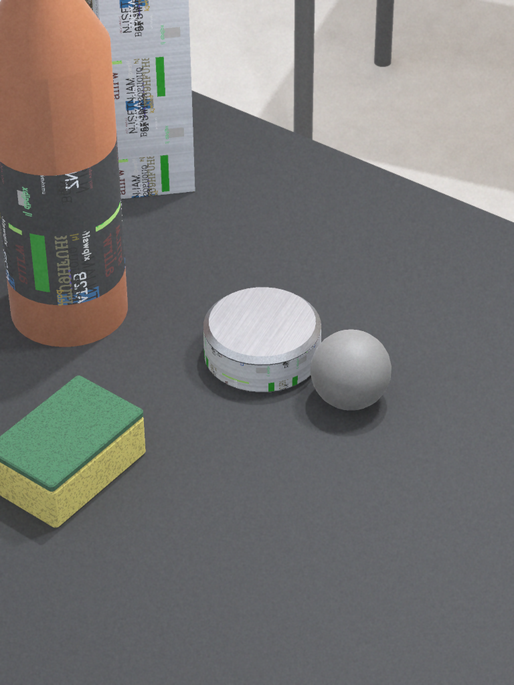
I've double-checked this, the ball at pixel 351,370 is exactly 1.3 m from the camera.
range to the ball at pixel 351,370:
1.3 m
